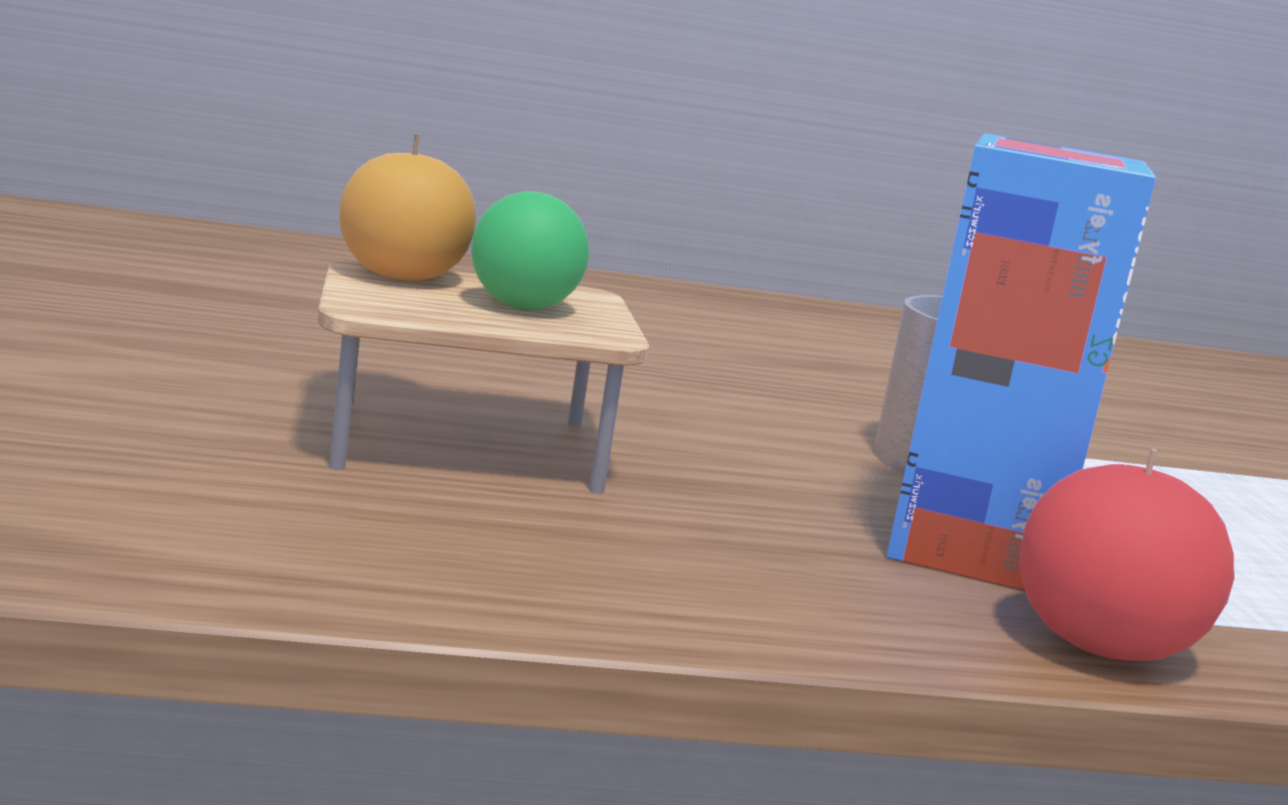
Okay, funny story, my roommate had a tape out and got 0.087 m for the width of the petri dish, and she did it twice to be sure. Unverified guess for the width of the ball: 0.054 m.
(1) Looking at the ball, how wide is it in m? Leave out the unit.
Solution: 0.055
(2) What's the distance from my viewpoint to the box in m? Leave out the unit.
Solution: 0.634
